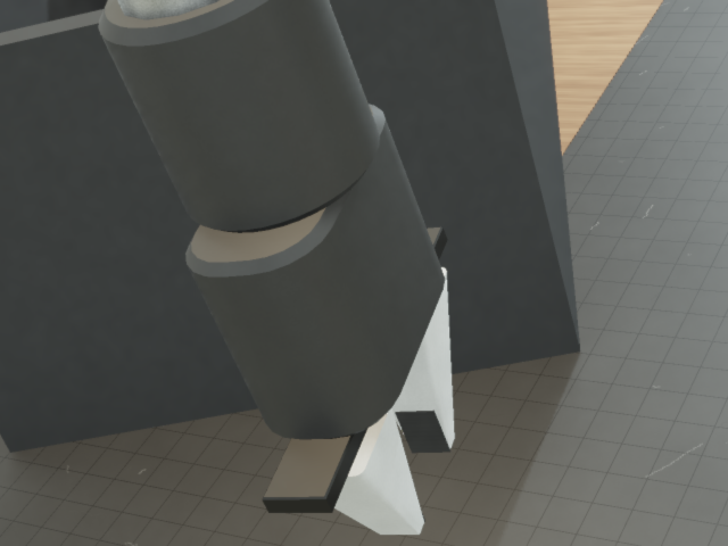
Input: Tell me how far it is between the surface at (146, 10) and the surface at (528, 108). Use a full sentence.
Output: A string stretched from the surface at (146, 10) to the surface at (528, 108) would measure 358 mm.
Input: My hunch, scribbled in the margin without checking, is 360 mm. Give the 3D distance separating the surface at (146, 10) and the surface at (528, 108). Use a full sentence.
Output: A straight line from the surface at (146, 10) to the surface at (528, 108) would be 358 mm long.
